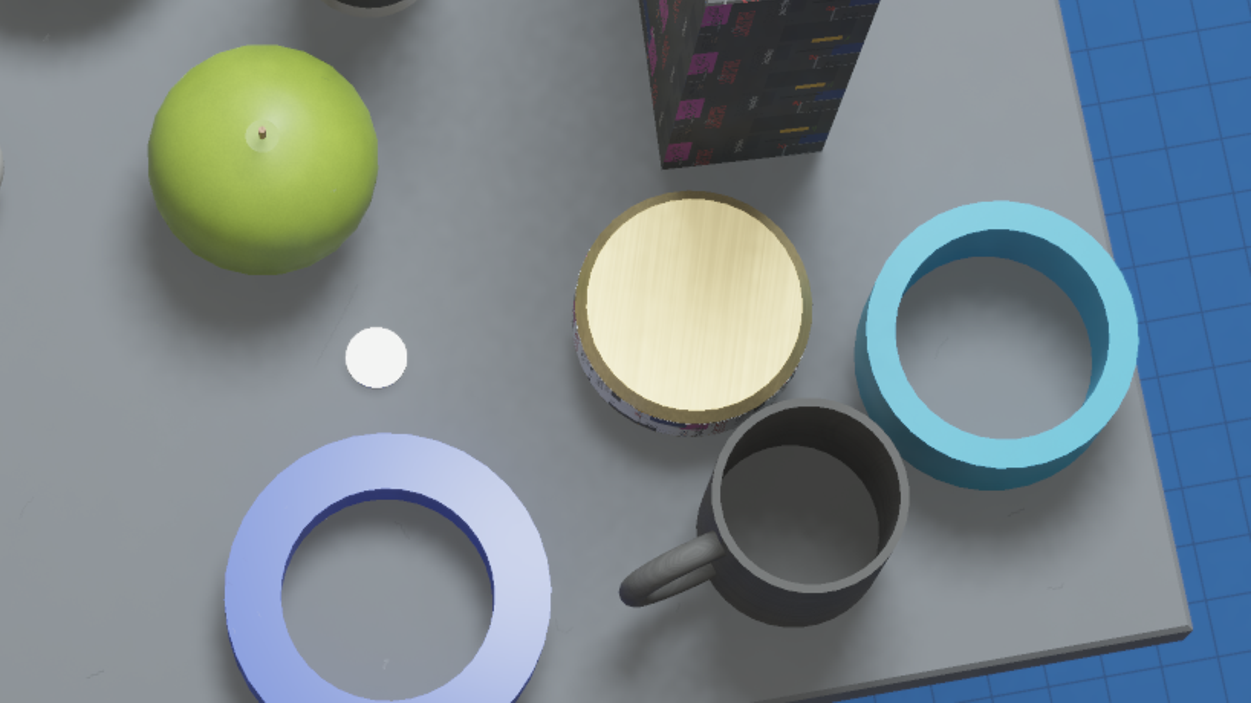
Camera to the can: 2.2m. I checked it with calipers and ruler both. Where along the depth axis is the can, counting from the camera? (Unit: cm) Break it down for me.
Depth ~ 220.0 cm, as given
So the depth is 220.0 cm.
